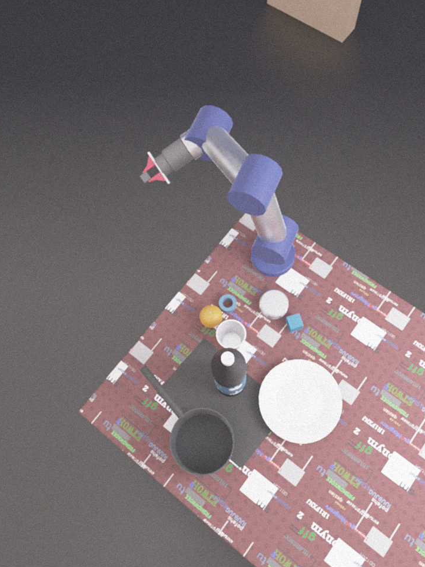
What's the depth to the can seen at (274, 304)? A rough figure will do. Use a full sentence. The camera sees the can seen at (274, 304) at a depth of 1.6 m.
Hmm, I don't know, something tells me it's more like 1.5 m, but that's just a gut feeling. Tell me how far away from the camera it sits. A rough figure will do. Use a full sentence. Relative to the camera, the can seen at (274, 304) sits at a depth of 1.6 m.
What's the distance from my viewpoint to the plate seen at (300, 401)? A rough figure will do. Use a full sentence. Relative to the camera, the plate seen at (300, 401) sits at a depth of 1.5 m.
